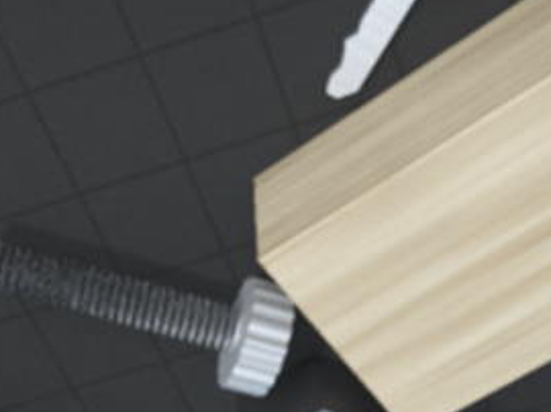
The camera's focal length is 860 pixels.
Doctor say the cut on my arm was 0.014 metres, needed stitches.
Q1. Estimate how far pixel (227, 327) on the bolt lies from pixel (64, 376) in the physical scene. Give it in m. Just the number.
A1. 0.047

